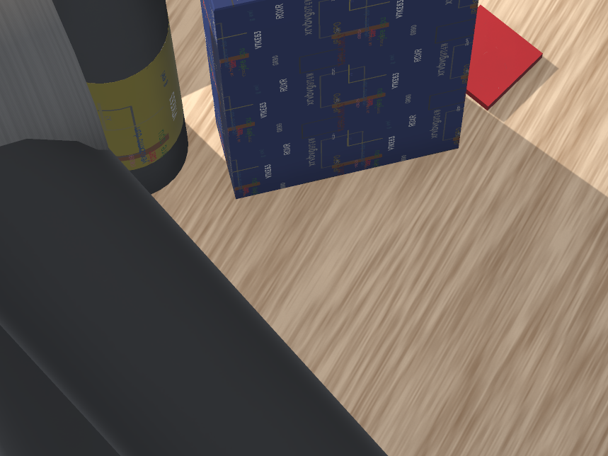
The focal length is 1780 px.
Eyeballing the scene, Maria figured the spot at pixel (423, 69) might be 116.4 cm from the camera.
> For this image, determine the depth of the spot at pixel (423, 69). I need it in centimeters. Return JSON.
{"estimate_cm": 104.7}
